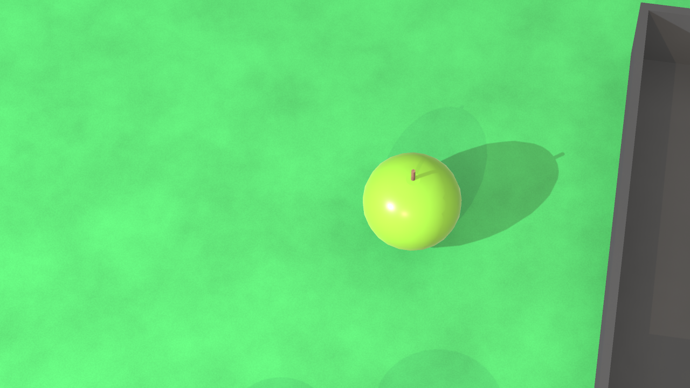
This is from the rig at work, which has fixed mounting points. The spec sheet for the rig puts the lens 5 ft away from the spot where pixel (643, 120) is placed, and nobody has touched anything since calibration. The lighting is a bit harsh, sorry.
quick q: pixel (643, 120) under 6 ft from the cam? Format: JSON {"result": true}
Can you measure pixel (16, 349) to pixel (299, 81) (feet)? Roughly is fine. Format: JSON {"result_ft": 1}
